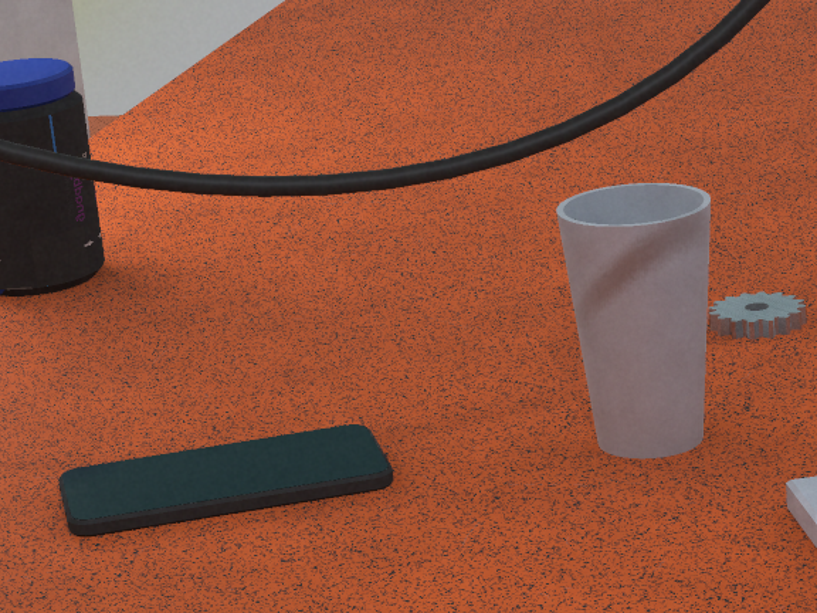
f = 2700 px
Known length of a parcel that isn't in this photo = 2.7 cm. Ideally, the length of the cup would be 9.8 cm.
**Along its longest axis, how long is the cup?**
Approximately 12.4 cm.

